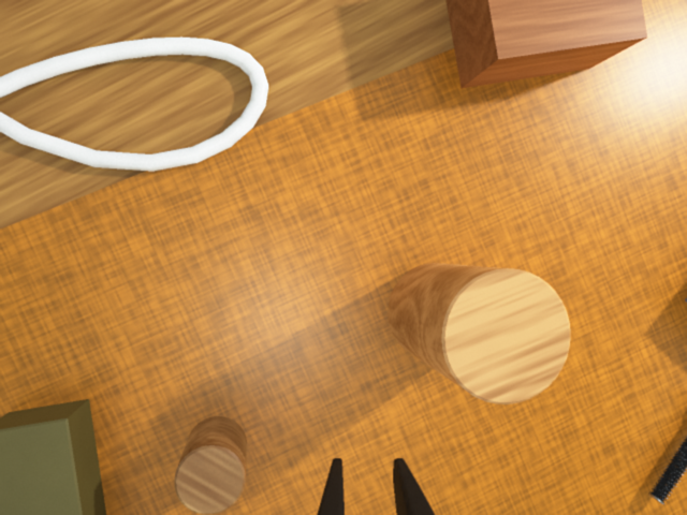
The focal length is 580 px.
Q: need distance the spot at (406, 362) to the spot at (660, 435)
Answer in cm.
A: 13.1 centimeters
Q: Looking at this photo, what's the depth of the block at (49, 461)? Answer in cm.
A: 20.7 centimeters
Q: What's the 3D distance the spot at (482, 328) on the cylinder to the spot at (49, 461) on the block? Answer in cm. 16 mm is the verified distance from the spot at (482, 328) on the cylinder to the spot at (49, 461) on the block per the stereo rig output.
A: Roughly 16 centimeters. The 16 mm figure must have the wrong number or unit.
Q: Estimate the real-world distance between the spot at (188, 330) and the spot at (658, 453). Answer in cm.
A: 22.7 centimeters
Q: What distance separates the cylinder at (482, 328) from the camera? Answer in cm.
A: 18 centimeters
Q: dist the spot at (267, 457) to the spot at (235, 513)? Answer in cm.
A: 2.7 centimeters
